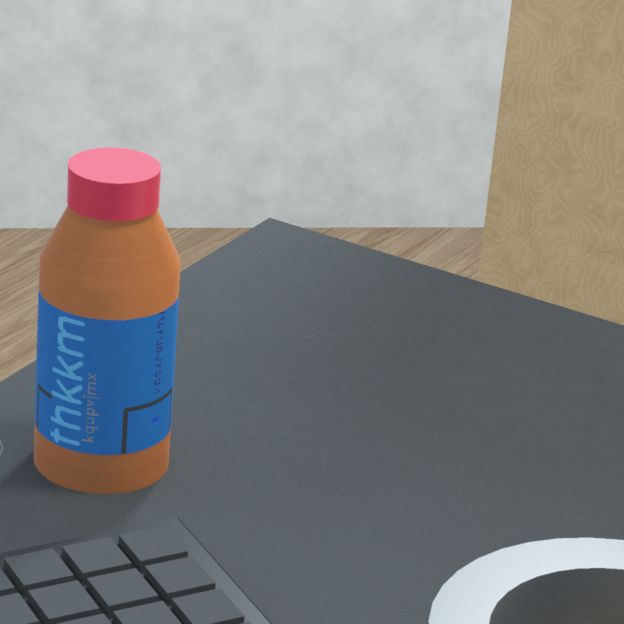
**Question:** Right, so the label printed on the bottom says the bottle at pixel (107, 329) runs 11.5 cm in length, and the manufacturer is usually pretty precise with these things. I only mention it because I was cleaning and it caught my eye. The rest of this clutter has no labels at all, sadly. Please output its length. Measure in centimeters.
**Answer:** The longest visible dimension of the bottle at pixel (107, 329) is 11.5 cm.

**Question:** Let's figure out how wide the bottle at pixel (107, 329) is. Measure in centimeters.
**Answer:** For the bottle at pixel (107, 329), the width is 4.5 cm.

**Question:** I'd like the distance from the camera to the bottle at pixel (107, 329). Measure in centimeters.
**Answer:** The camera depth at the bottle at pixel (107, 329) is 74.9 cm.

